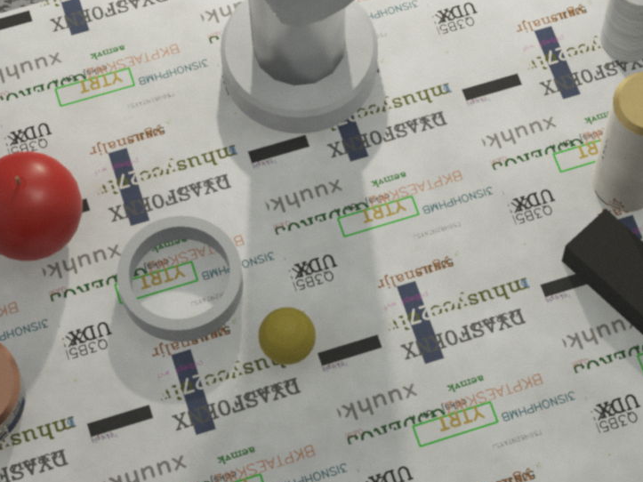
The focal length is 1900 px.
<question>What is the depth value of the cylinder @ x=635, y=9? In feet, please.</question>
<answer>approximately 4.8 feet</answer>
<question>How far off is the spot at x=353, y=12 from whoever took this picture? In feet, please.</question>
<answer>approximately 4.9 feet</answer>
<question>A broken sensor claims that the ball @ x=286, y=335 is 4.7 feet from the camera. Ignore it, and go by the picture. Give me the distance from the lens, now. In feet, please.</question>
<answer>approximately 4.5 feet</answer>
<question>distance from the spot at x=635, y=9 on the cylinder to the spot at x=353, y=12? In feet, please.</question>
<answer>approximately 0.7 feet</answer>
